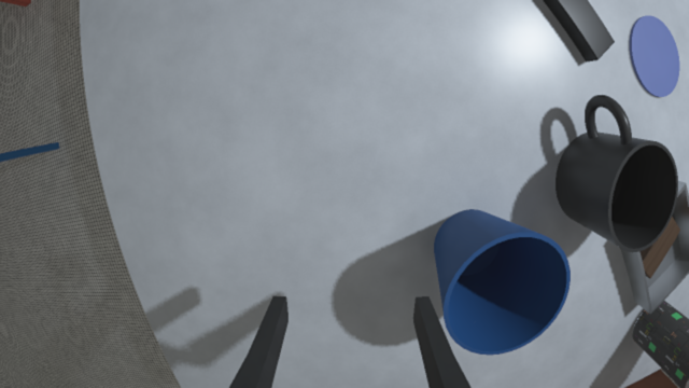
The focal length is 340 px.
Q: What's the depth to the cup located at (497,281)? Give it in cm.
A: Approx. 25.9 centimetres
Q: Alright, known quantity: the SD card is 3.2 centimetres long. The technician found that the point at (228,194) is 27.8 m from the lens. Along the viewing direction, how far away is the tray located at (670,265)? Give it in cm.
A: Approx. 27.8 centimetres
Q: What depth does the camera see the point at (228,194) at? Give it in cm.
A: It looks closer to 27.8 centimetres, so I'd double-check that 27.8 m.
